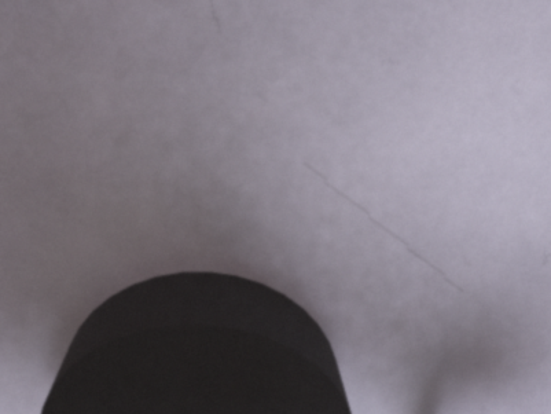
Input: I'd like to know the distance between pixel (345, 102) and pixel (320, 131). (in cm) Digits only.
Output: 0.6
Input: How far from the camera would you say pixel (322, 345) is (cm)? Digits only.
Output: 9.4
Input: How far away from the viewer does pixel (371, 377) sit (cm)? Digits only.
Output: 10.8
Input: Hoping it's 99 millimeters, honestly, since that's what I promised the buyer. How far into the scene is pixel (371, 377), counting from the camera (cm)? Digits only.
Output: 10.8
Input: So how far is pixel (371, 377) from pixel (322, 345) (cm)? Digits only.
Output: 2.1
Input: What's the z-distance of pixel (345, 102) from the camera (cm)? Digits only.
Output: 8.7
